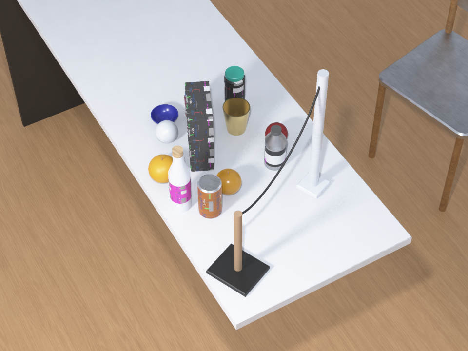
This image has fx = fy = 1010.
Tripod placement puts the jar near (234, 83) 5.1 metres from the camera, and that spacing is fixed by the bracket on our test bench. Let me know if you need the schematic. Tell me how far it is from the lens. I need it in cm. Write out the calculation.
Depth ~ 510.0 cm (given)
No estimate is needed, so the answer is 510.0 cm.
